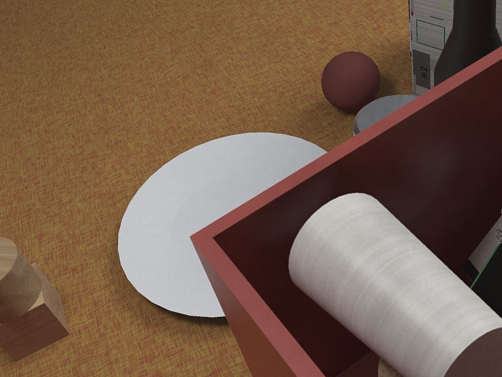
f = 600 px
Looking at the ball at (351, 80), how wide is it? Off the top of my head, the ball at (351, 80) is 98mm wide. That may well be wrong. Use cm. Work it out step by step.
Distance from the camera ≈ 67.6 cm
Endpoints: (321, 81), (380, 81)
Apparent size = 380 - 321 = 59 px
Real size = distance from the camera · apparent size / focal length = 67.6 · 59 / 600 = 6.6 cm
